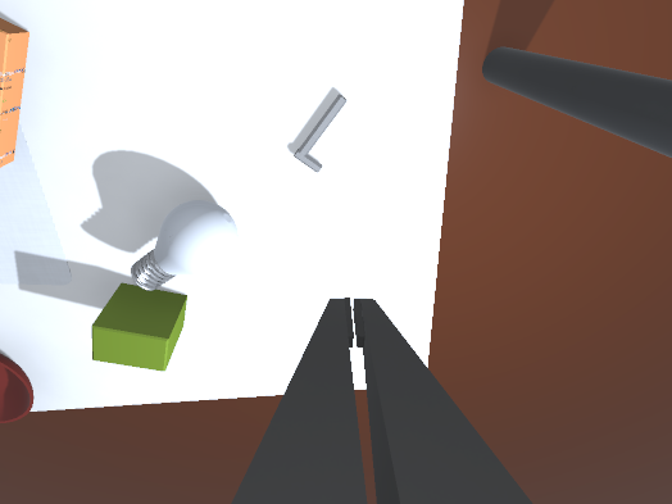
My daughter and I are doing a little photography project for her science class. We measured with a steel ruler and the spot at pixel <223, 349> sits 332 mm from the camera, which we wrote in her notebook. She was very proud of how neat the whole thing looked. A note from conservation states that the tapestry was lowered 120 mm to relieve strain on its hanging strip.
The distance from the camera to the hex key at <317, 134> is 233 mm.
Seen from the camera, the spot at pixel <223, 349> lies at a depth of 332 mm.
